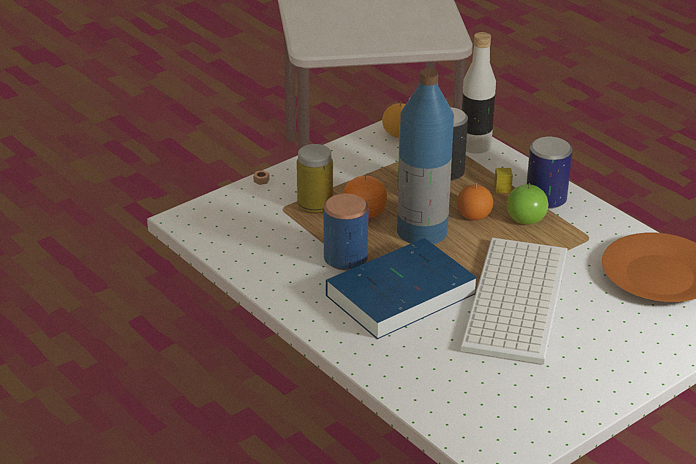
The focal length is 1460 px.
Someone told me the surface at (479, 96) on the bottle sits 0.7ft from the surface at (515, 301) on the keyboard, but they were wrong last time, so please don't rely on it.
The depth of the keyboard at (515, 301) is 7.7ft.
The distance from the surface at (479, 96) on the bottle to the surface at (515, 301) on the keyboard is 1.6ft.
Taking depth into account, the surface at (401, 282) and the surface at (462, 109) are 1.6ft apart.
